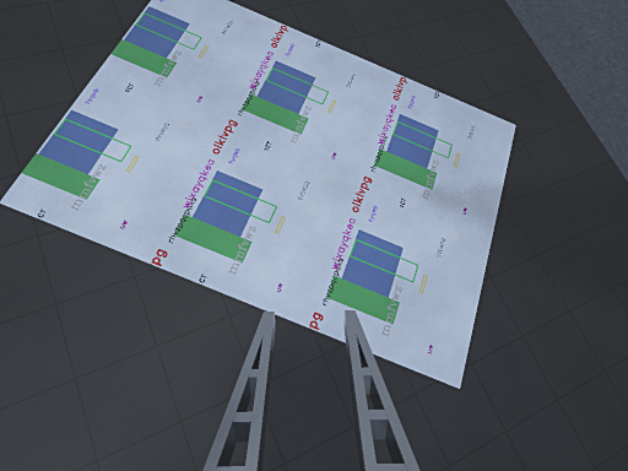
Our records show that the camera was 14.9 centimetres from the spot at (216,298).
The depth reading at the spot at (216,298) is 14.9 centimetres.
